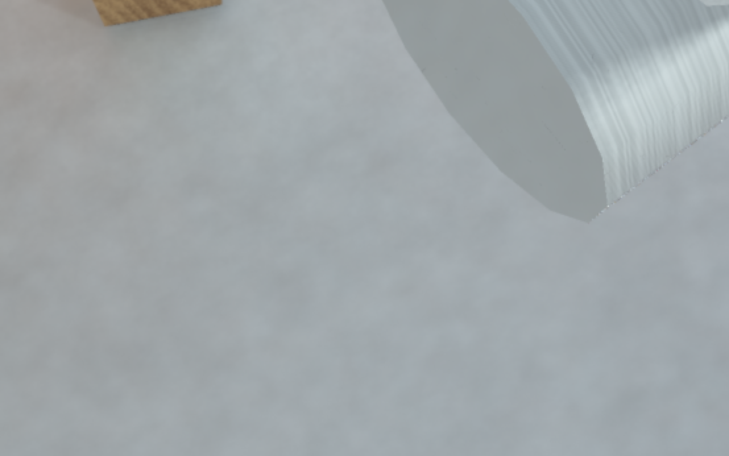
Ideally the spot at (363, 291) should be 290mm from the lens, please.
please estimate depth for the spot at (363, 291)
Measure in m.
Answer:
2.144
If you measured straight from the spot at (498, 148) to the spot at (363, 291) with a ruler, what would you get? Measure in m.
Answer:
1.536
